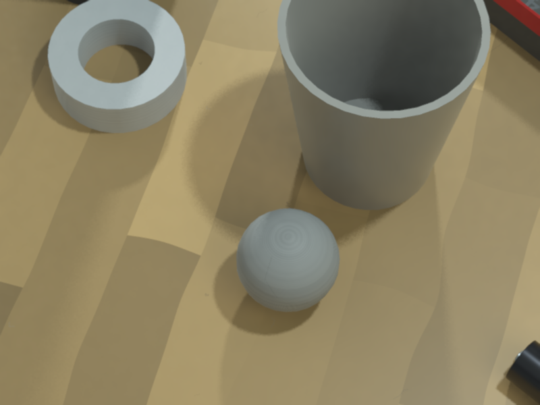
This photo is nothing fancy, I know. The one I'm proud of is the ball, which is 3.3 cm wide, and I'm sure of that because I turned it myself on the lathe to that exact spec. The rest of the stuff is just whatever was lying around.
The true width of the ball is 3.3 cm.
